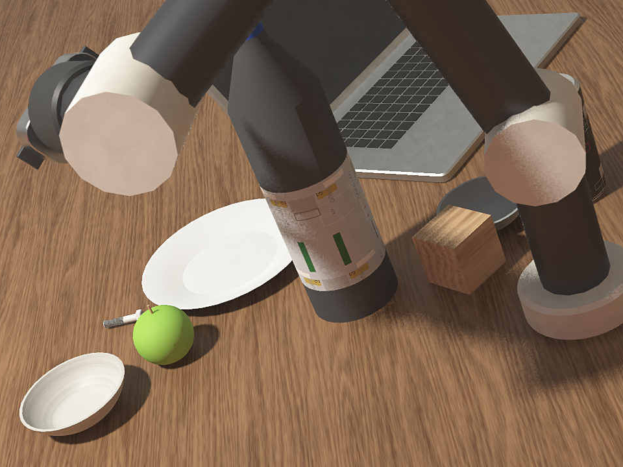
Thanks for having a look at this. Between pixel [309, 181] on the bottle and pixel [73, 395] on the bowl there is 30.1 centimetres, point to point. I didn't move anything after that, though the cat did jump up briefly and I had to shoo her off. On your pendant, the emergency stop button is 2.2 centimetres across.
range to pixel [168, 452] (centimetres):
99.9
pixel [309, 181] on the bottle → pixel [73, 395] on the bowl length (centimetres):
30.1
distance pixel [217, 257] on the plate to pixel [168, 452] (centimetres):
26.4
